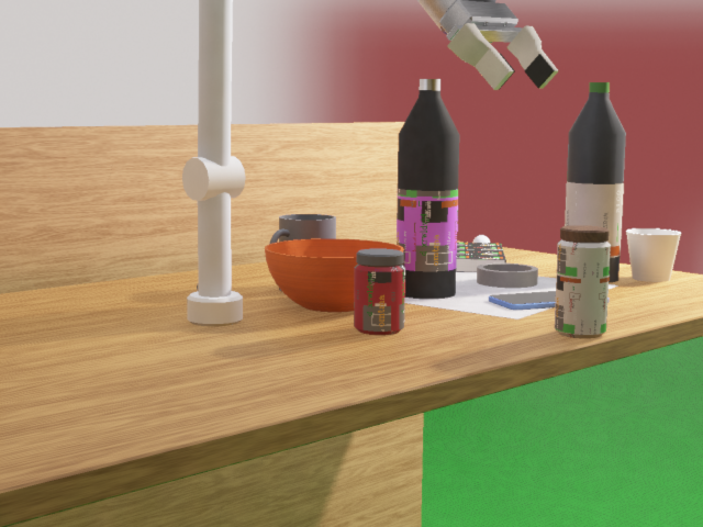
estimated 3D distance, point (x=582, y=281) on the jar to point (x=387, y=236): 916 millimeters
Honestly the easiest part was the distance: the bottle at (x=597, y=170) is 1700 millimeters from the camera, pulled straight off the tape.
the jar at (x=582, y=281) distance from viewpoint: 1317 millimeters
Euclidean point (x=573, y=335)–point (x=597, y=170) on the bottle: 449 millimeters
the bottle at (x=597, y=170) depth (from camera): 1700 millimeters
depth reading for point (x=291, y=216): 1664 millimeters
